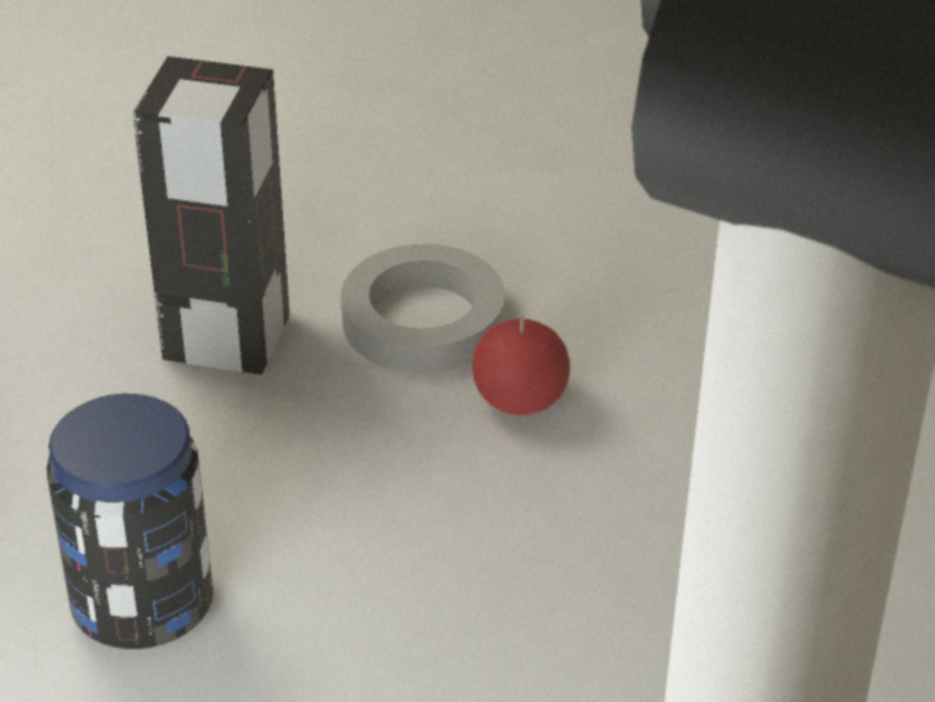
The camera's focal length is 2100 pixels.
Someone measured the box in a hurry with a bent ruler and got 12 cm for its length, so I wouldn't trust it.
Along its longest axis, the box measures 21.5 cm.
